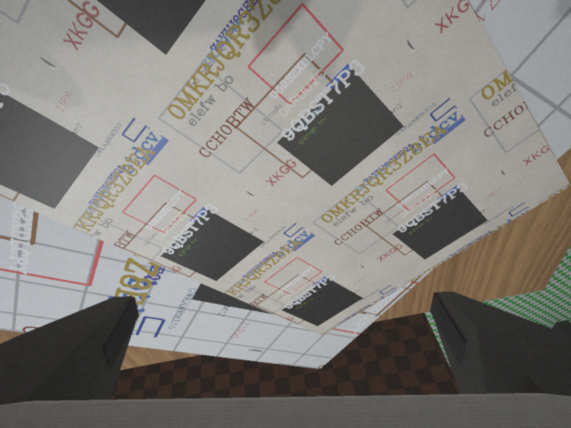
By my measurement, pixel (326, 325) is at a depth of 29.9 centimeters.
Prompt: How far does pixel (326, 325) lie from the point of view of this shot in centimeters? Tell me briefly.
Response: I'll go with the given 29.9 centimeters.

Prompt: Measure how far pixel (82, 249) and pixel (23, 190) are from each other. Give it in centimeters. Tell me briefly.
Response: It comes to 4.7 centimeters.

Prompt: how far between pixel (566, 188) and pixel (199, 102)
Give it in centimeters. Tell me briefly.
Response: I get 22.9 centimeters.

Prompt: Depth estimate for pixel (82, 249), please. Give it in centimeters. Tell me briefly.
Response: The depth is 20.9 centimeters.

